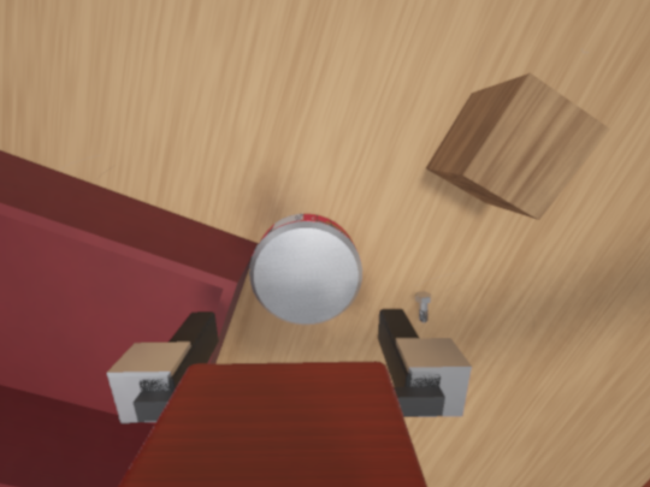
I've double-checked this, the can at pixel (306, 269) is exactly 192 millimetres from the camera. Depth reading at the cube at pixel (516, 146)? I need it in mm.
The depth is 154 millimetres.
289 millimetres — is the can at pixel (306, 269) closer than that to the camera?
yes
